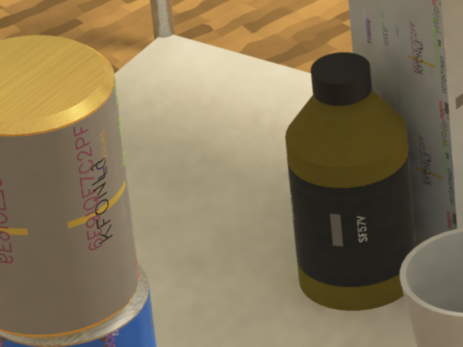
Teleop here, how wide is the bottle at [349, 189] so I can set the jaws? 0.2 feet or so.
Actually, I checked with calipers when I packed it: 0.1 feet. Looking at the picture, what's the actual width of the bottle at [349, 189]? The answer is 0.1 feet.
